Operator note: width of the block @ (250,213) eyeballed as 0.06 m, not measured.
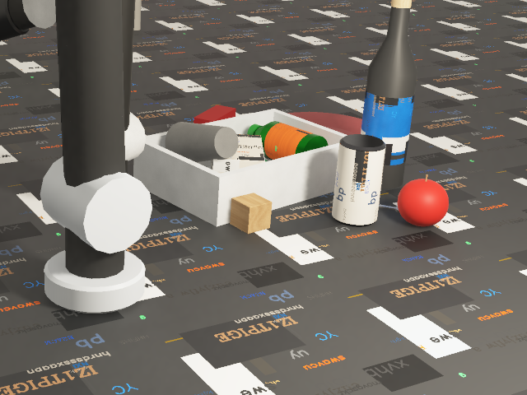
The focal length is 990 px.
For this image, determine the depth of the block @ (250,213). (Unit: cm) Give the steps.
True size ≈ 5.7 cm
Endpoints: (230, 211), (270, 214)
Size in the image = √((270 - 230)² + (214 - 211)²) = 40 px
Distance from the camera = focal length · true size / size in the image = 990 · 5.7 / 40 = 141.1 cm
